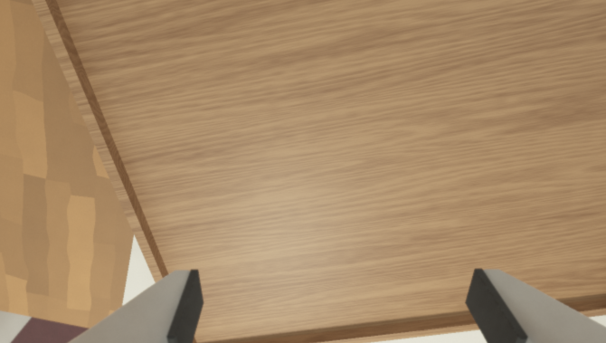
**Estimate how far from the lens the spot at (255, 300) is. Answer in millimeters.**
around 247 mm

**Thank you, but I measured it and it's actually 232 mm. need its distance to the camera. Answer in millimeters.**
232 mm

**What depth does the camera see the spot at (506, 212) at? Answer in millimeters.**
around 209 mm

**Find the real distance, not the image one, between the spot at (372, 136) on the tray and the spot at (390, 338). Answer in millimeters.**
around 134 mm

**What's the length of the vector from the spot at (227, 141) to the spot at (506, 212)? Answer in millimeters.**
around 156 mm

